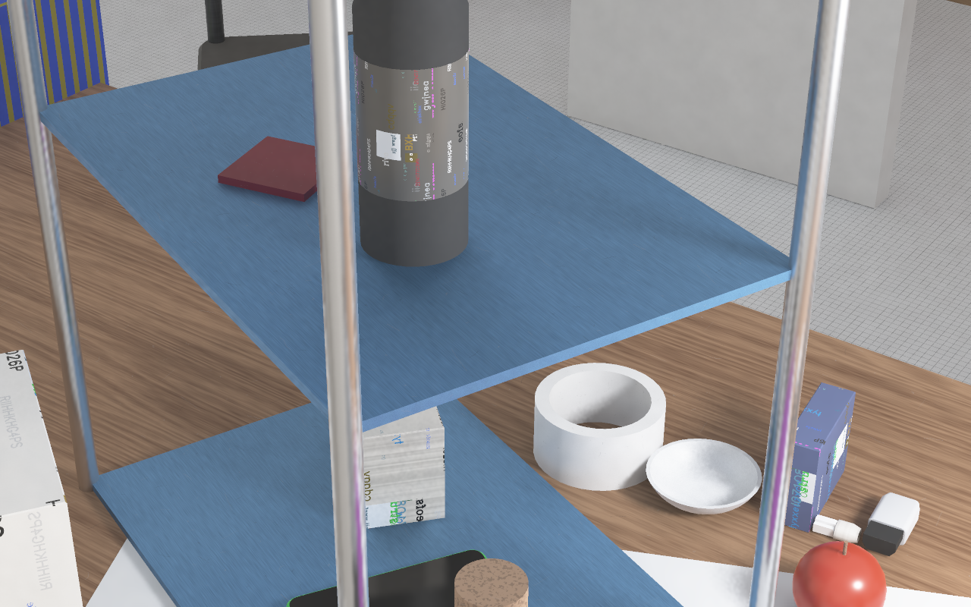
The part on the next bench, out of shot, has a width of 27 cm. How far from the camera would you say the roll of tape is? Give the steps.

True size ≈ 9.6 cm
Endpoints: (534, 424), (664, 429)
Size in pixels = sqrt((664 - 534)^2 + (429 - 424)^2) = 130 px
Focal length ≈ 1700 px
Depth = focal length * true size / size in pixels = 1700 * 9.6 / 130 = 125.5 cm
